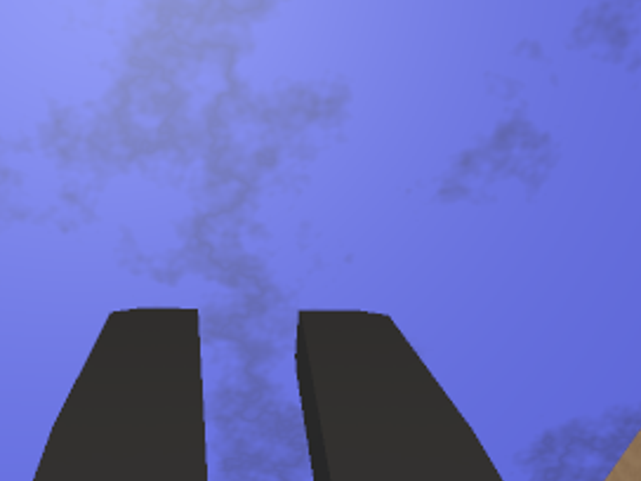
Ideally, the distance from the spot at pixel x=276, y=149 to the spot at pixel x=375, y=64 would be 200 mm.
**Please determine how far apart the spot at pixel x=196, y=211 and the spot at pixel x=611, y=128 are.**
About 109 mm.

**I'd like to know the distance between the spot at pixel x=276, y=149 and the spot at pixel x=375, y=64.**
About 34 mm.

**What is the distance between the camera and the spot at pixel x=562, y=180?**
About 350 mm.

